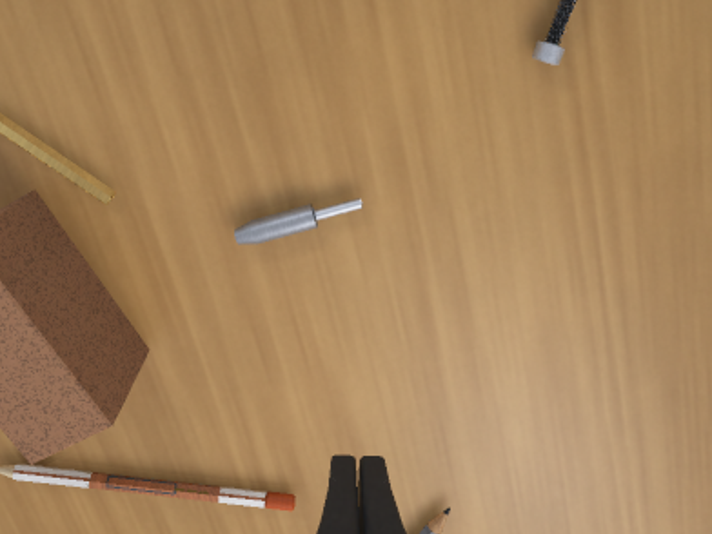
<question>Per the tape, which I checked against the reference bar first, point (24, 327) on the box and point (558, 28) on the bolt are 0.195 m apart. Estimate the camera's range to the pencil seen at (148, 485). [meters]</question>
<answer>0.301 m</answer>
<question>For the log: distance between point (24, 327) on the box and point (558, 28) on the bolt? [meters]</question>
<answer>0.195 m</answer>
